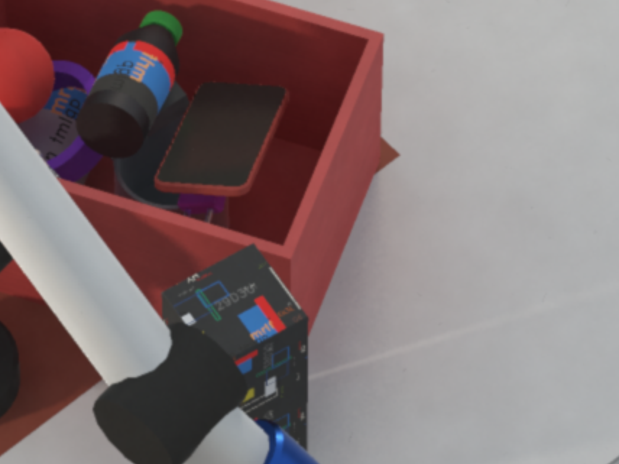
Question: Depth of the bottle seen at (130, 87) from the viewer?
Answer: 3.47 m

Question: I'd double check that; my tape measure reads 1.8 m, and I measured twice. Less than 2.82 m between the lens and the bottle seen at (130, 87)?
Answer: yes

